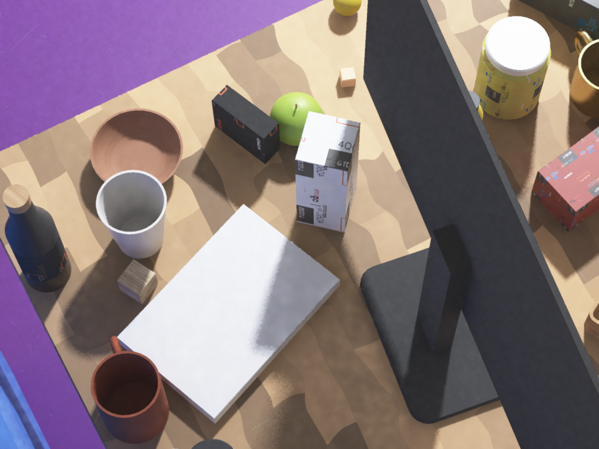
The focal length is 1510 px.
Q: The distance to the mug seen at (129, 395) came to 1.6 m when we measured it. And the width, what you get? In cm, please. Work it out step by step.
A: Depth ≈ 160.0 cm (as stated)
Edges: (95, 402), (160, 376)
Size in pixels = √((160 - 95)² + (402 - 376)²) = 70 px
Actual size = depth · size in pixels / focal length = 160.0 · 70 / 1510 = 7.4 cm
